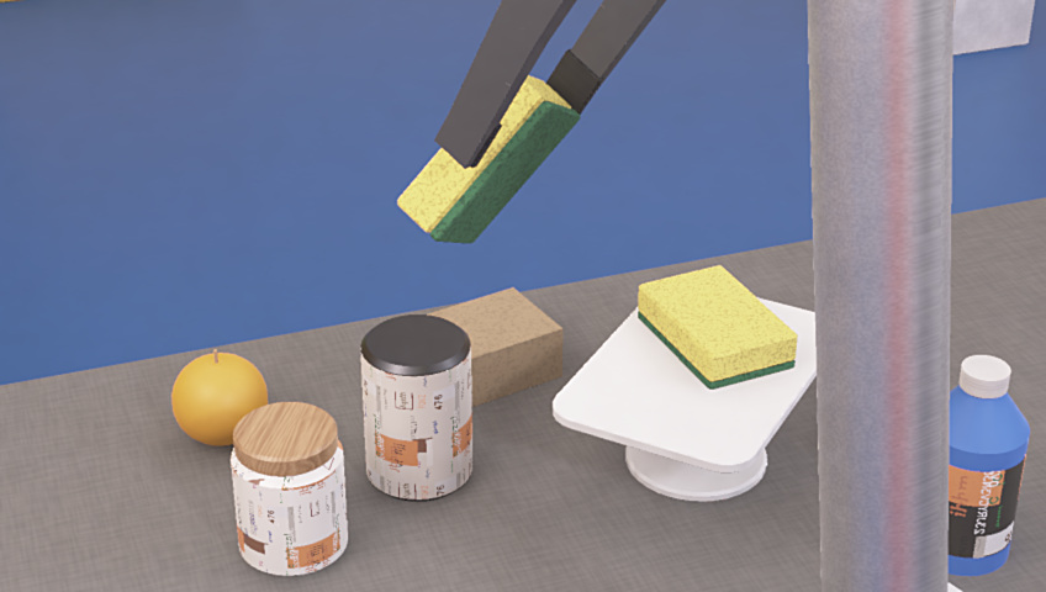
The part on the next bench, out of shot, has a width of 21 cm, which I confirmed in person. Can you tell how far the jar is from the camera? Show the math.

Actual span ≈ 6.9 cm
Endpoints: (235, 492), (344, 485)
Apparent span = √((344 - 235)² + (492 - 485)²) = 109 px
Focal length ≈ 1850 px
Depth = focal length × actual span / apparent span = 1850 × 6.9 / 109 = 117.1 cm
